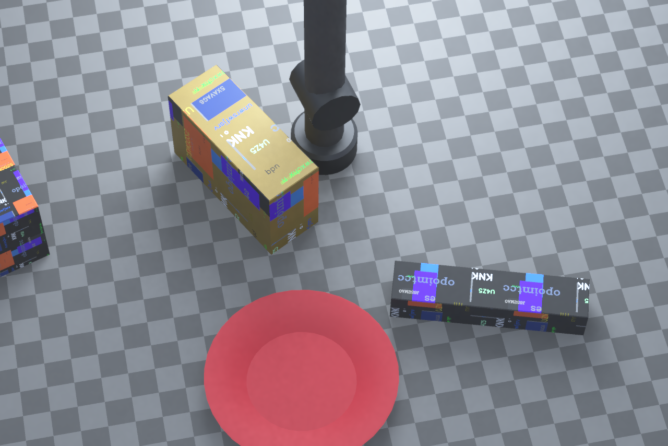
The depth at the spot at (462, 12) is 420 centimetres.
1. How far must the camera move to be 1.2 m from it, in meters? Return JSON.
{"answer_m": 3}
